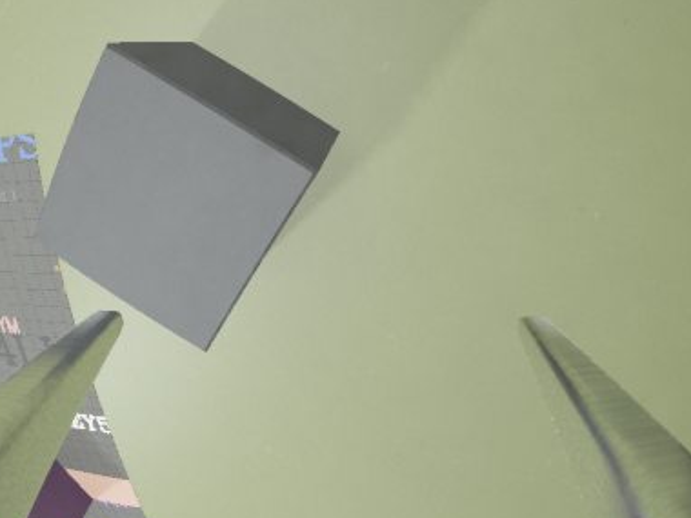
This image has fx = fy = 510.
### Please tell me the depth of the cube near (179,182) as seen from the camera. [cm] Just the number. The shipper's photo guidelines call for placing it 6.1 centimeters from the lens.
11.9

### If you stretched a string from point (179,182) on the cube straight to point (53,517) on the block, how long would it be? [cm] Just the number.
23.7

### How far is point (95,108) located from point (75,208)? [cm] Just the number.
2.8

